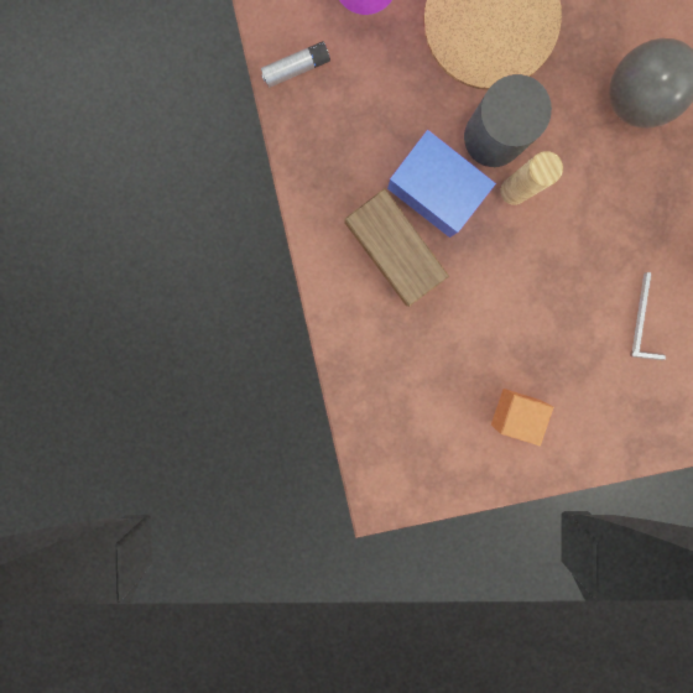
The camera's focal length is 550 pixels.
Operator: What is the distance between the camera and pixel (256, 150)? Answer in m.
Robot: 1.296 m
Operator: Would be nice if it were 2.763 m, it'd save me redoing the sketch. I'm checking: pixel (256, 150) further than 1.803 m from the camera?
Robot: No
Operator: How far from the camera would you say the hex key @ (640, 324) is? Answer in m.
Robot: 0.418 m
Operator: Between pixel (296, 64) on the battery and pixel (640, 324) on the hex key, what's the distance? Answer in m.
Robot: 0.322 m
